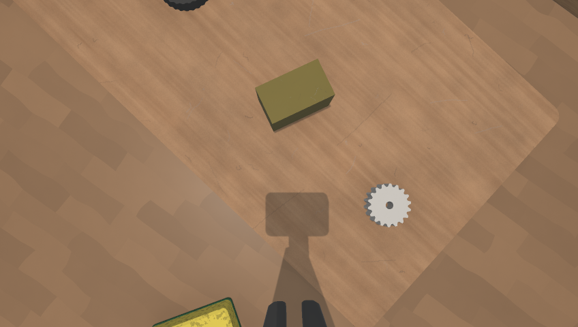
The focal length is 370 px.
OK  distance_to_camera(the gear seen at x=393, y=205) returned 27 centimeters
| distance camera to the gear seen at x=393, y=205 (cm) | 27 |
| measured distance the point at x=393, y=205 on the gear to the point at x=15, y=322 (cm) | 30 |
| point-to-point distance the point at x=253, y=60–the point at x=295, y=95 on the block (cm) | 6 |
